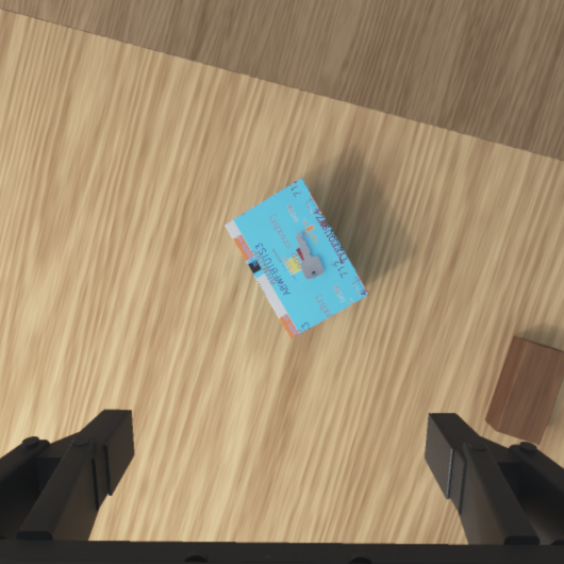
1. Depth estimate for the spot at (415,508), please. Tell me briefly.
The depth is 50.1 centimeters.
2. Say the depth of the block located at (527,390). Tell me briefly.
44.9 centimeters, roughly.
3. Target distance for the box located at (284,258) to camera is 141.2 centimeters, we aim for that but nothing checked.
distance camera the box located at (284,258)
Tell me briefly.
Depth: 42.1 centimeters.
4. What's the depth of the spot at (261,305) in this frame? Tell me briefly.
50.6 centimeters from the camera.
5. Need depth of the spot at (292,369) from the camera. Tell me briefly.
50.7 centimeters or so.
